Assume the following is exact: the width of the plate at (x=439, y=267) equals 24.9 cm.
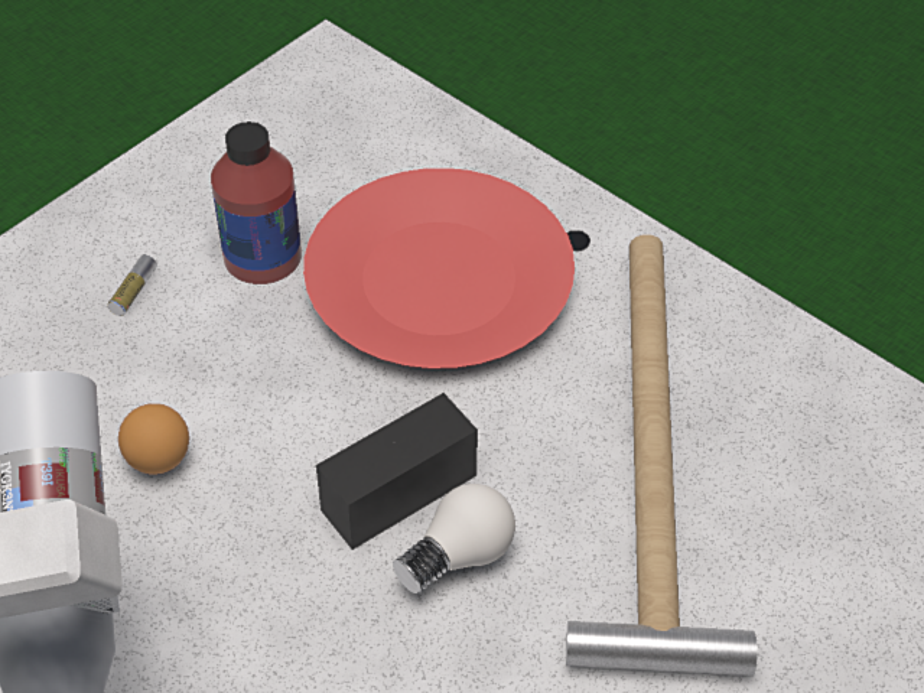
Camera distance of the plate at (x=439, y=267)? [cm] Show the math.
Physical span ≈ 24.9 cm (your figure)
Opposite edges: (303, 267), (573, 267)
Apparent span = 573 - 303 = 270 px
Focal length ≈ 1560 px
Depth = focal length · physical span / apparent span = 1560 · 24.9 / 270 = 143.9 cm
